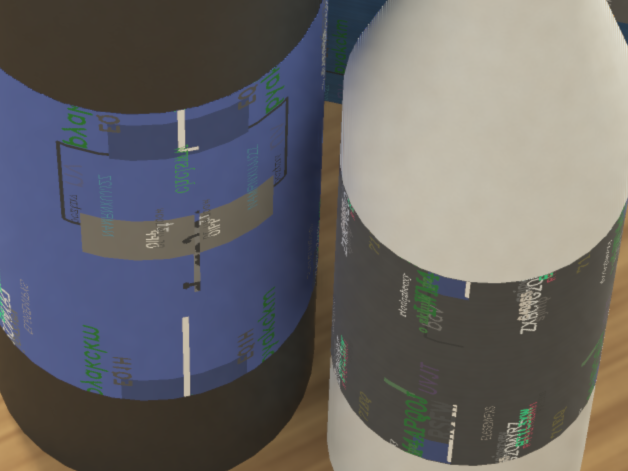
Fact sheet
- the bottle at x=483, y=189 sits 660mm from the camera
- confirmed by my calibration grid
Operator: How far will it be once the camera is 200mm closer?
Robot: 460mm
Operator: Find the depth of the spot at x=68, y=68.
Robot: 652mm
